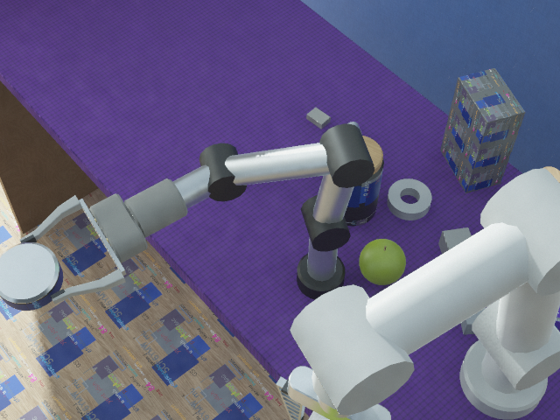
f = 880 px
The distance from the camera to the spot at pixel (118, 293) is 2222 mm.
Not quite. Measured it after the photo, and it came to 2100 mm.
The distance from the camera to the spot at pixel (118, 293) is 2100 mm.
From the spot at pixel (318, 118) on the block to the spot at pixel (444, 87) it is 608 mm.
